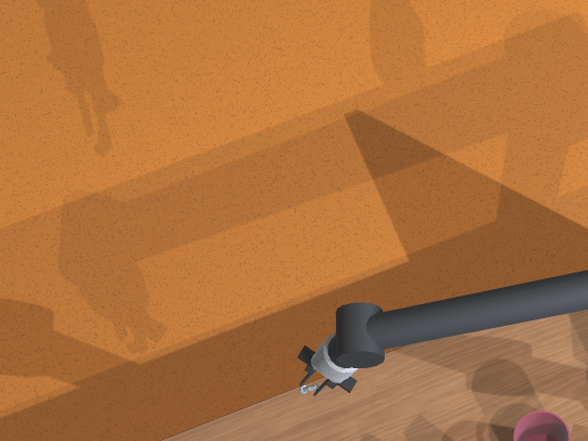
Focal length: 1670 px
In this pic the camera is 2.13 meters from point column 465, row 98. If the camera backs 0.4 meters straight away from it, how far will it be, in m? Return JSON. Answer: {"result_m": 2.53}
